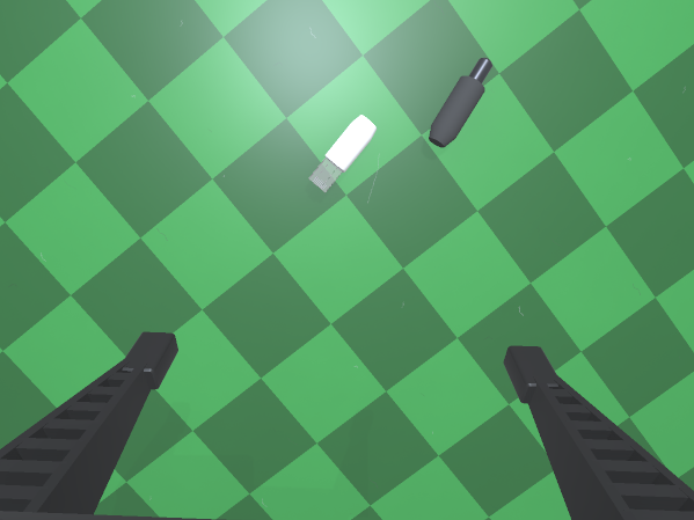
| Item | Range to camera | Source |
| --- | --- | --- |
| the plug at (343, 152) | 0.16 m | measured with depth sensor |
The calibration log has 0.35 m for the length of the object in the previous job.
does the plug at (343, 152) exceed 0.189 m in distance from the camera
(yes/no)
No
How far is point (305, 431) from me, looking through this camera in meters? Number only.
0.186
